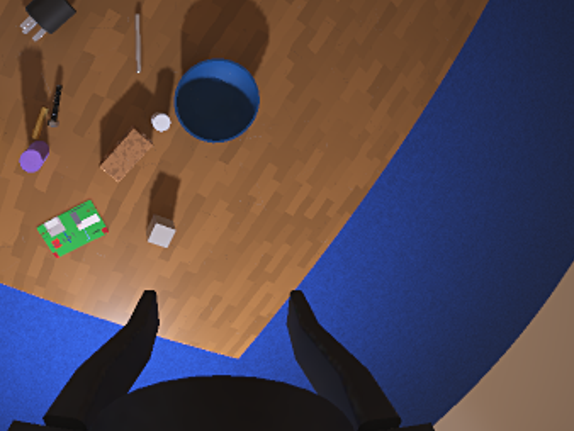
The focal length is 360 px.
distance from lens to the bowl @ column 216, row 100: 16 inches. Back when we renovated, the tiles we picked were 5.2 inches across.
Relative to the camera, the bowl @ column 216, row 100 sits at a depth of 16 inches.
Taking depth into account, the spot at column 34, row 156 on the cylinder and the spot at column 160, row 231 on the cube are 6.9 inches apart.
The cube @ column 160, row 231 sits 16.5 inches from the camera.
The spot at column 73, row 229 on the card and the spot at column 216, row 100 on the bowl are 9.4 inches apart.
